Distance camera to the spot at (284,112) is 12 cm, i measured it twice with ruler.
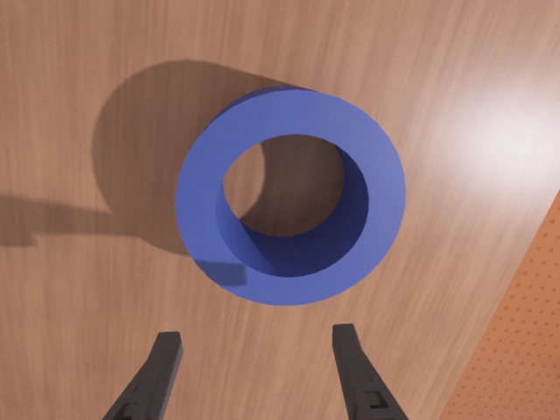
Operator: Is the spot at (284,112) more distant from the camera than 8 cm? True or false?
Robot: true
